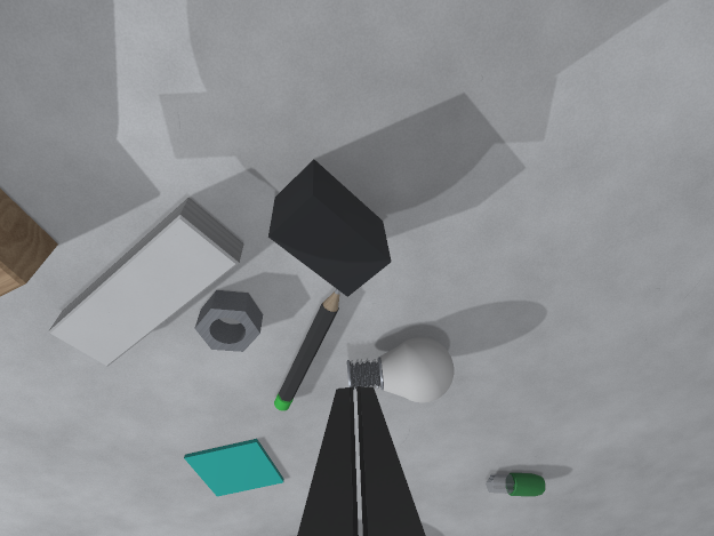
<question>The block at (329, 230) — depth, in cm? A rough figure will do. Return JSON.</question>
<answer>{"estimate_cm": 17}</answer>
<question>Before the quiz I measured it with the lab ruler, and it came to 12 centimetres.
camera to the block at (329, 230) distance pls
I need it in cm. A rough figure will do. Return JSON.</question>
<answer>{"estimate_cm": 12}</answer>
